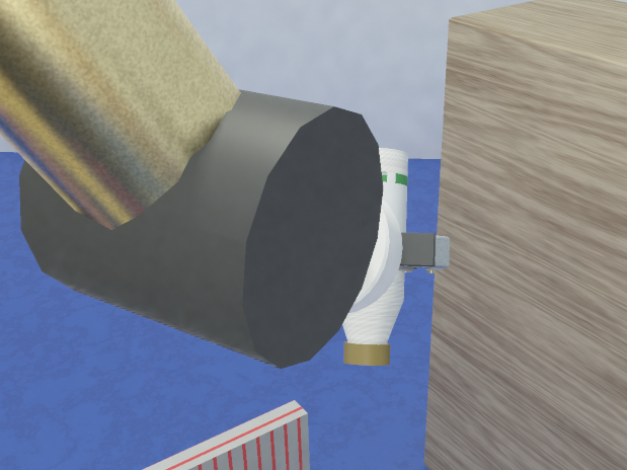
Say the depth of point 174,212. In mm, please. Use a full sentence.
The camera is separated from point 174,212 by 197mm.
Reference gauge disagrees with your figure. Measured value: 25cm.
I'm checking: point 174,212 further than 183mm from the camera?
Yes.
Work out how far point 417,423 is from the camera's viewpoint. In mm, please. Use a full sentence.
In camera coordinates, point 417,423 has a depth of 2585mm.
